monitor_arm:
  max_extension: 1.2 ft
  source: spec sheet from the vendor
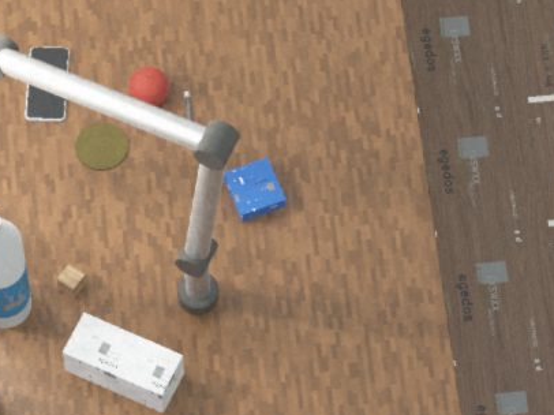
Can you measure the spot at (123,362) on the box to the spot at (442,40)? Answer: 5.2 ft.
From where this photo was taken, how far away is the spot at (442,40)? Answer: 21.3 ft.
